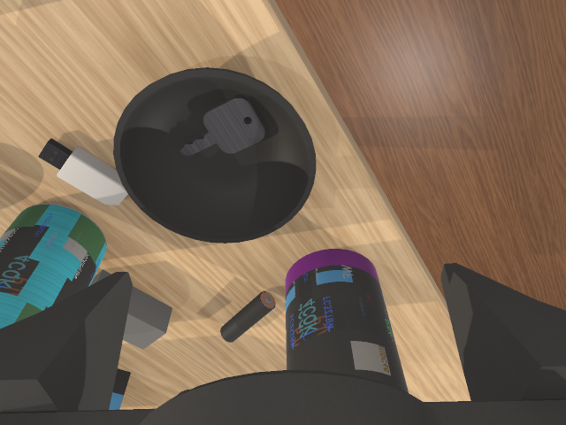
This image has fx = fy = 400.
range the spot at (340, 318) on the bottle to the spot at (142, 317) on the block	5.4 inches
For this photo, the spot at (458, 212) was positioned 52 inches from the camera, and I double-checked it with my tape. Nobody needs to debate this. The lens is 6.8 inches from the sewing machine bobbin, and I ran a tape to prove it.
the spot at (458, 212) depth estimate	52 inches
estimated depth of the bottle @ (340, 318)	7.9 inches
